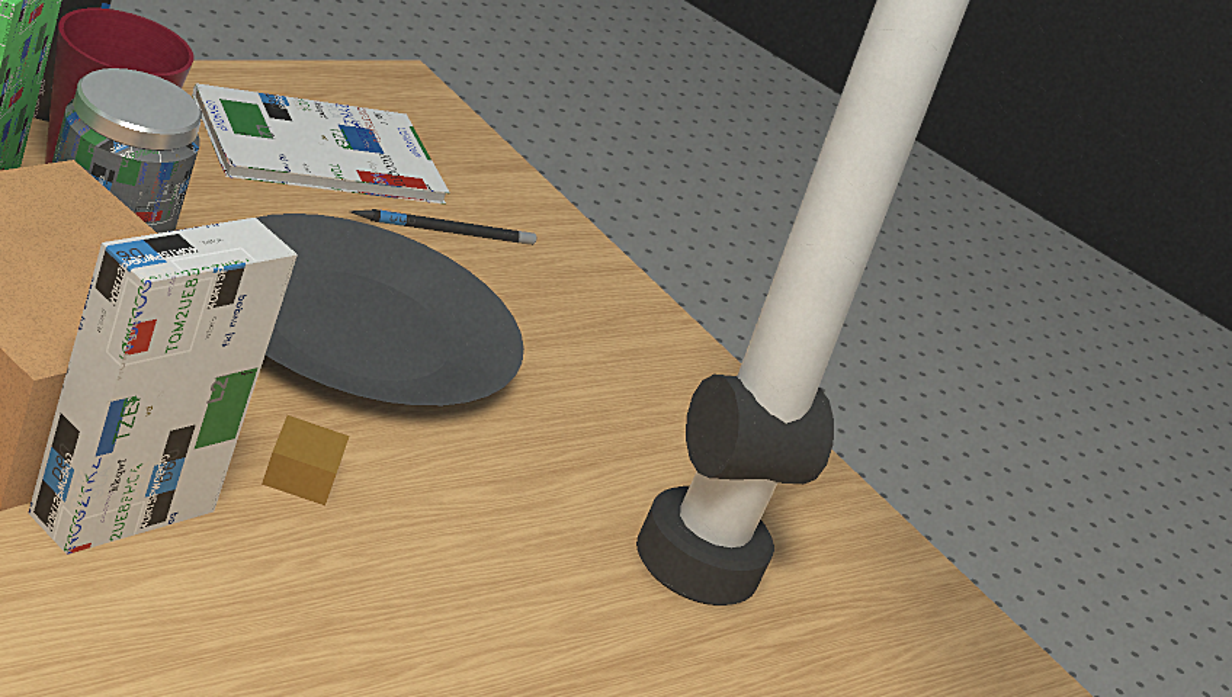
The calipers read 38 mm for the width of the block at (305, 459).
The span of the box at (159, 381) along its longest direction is 181 mm.
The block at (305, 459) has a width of 38 mm.
